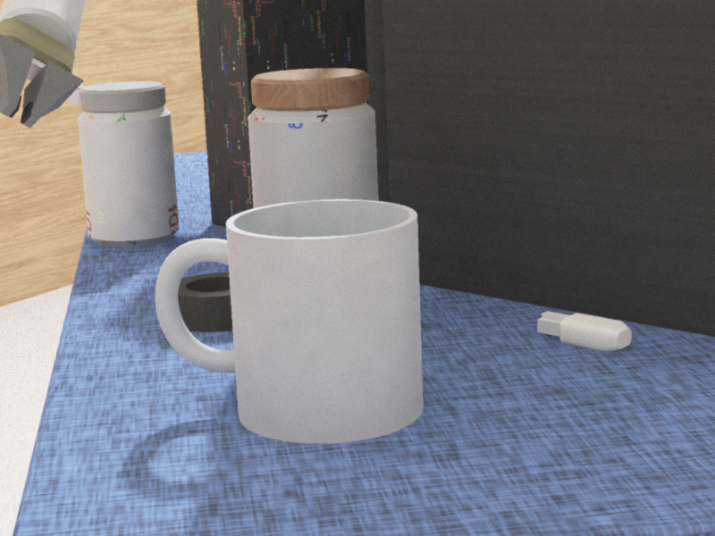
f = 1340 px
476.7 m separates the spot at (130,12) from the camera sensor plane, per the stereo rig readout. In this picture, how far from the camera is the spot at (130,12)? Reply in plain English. That 476.7 m doesn't fit this picture. I'd estimate 476.7 cm.
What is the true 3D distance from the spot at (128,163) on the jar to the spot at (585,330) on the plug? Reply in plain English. roughly 36.7 cm
